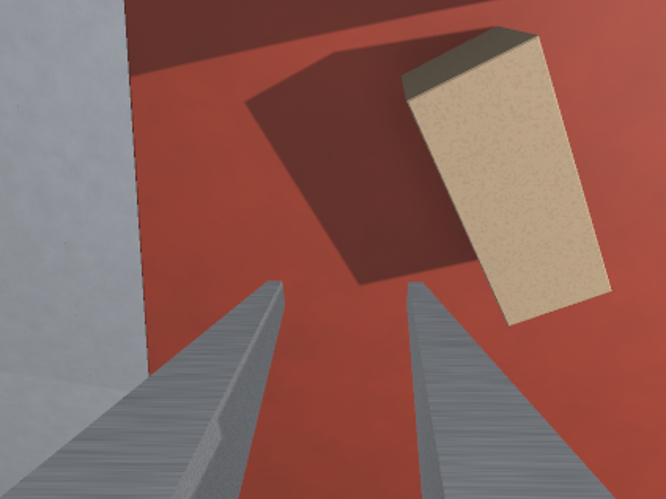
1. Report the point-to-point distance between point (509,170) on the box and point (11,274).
1534mm
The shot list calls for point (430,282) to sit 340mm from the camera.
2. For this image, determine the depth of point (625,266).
335mm
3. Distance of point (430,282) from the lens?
365mm
